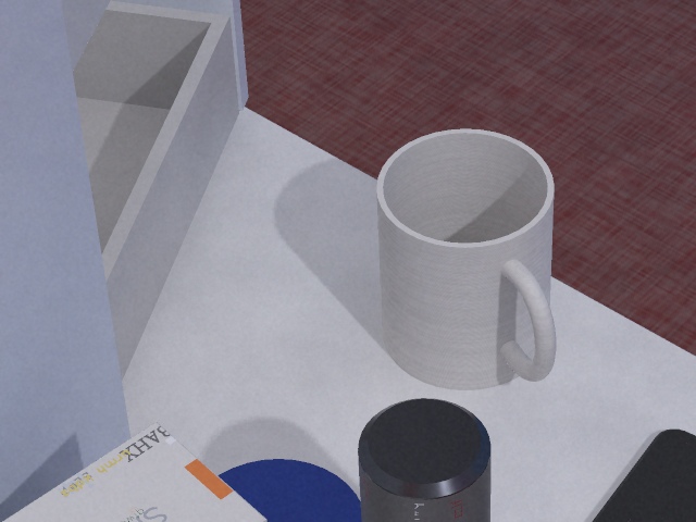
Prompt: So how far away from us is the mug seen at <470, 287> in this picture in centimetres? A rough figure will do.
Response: Approximately 103 centimetres

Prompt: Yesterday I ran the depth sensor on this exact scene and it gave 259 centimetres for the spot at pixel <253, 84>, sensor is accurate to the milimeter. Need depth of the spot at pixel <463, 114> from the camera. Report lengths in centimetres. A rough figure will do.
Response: Approximately 254 centimetres

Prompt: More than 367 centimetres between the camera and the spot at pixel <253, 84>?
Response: Nope

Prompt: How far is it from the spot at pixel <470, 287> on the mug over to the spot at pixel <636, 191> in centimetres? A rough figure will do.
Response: Approximately 143 centimetres

